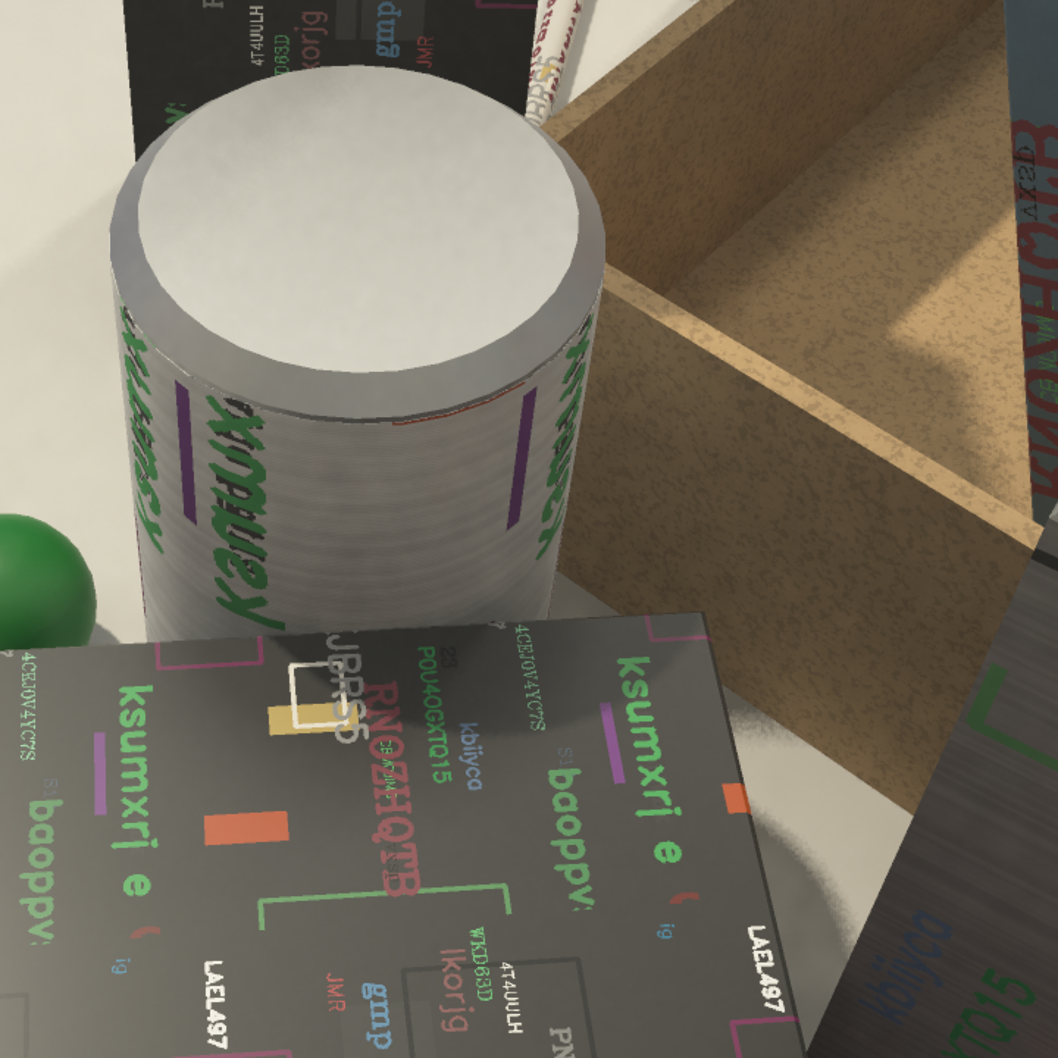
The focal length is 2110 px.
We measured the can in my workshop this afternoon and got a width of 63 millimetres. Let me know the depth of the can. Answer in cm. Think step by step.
Actual size = 6.3 cm (given)
Edge pixels: (120, 361), (594, 334)
Apparent size = sqrt((594 - 120)^2 + (361 - 334)^2) = 475 px
Depth = focal length * actual size / apparent size = 2110 * 6.3 / 475 = 28.0 cm
